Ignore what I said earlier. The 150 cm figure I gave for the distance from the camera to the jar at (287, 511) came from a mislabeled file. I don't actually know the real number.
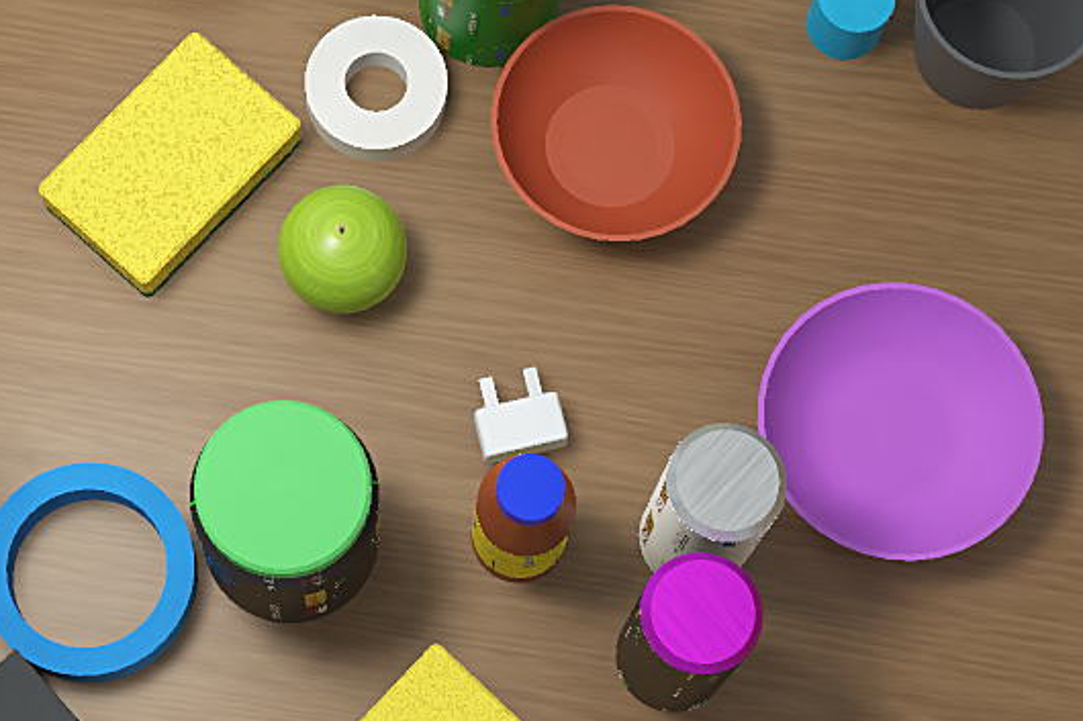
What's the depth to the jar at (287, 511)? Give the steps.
True size ~ 8.3 cm
Opposite edges: (191, 511), (379, 511)
Apparent size = 379 - 191 = 188 px
Focal length ~ 2660 px
Distance = focal length * true size / apparent size = 2660 * 8.3 / 188 = 117.4 cm
